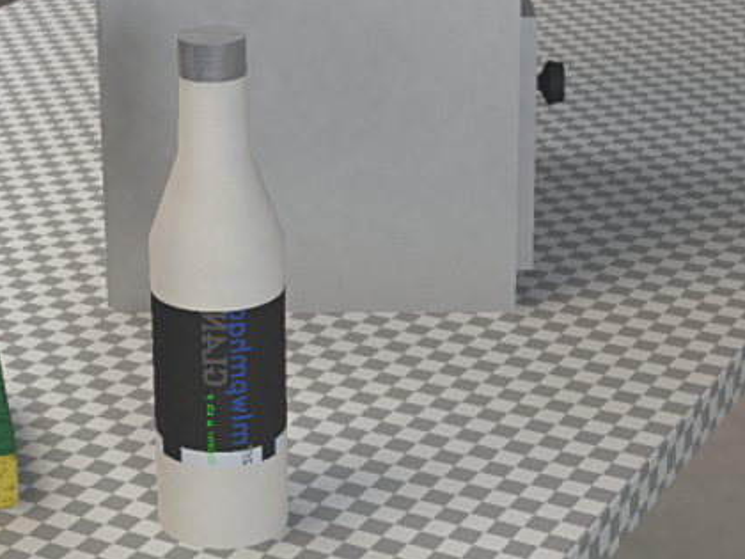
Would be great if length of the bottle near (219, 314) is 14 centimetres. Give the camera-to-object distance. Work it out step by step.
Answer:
True size ≈ 23.5 cm
Edge pixels: (213, 25), (222, 547)
Size in pixels = √((222 - 213)² + (547 - 25)²) = 522 px
Focal length ≈ 2170 px
Distance = focal length · true size / size in pixels = 2170 · 23.5 / 522 = 97.7 cm
